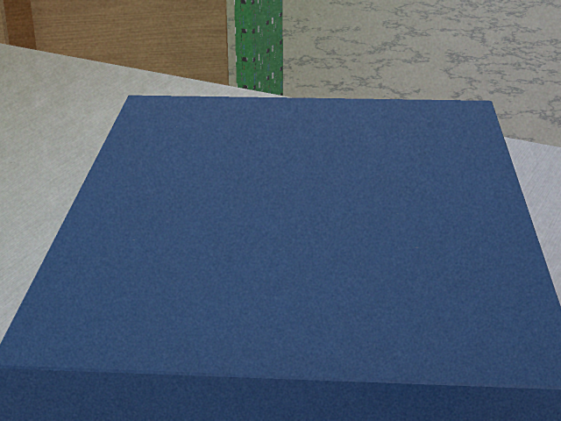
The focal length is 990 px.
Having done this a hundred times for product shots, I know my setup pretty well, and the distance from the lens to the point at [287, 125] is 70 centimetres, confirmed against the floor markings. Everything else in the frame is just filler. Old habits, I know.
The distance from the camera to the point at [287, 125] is 70 centimetres.
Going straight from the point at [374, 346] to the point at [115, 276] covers 14.7 centimetres.
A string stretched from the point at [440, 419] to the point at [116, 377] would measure 15.1 centimetres.
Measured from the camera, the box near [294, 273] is 52.8 centimetres away.
